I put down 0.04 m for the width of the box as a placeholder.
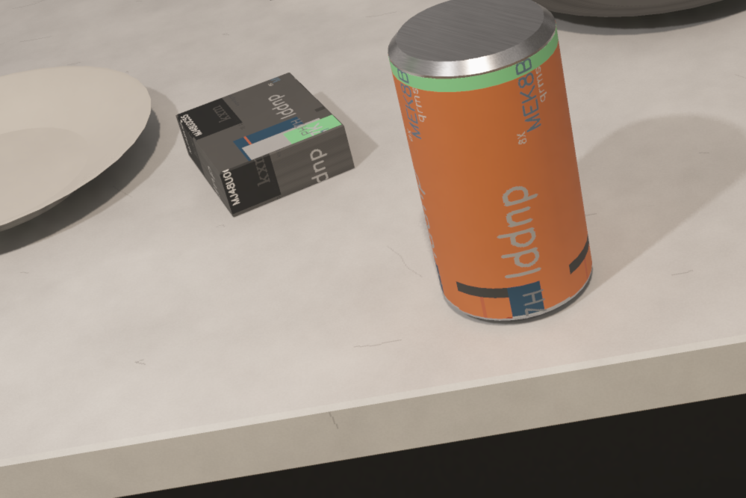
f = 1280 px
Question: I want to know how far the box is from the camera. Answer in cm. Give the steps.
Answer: Real size: about 7.6 cm
Edge pixels: (198, 168), (332, 114)
Size in the image = sqrt((332 - 198)^2 + (168 - 114)^2) = 144 px
Depth = focal length * real size / size in the image = 1280 * 7.6 / 144 = 67.6 cm
